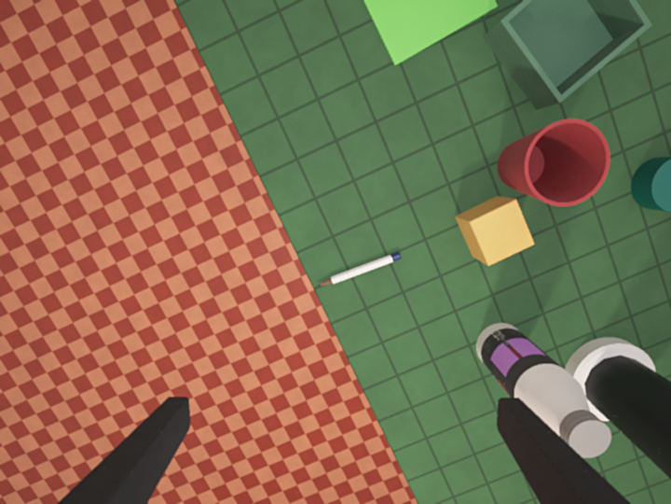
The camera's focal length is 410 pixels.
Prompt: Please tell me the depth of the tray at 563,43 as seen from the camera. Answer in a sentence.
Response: The distance between the lens and the tray at 563,43 is 0.388m.

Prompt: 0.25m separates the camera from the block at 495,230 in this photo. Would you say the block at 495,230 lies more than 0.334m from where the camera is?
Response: no

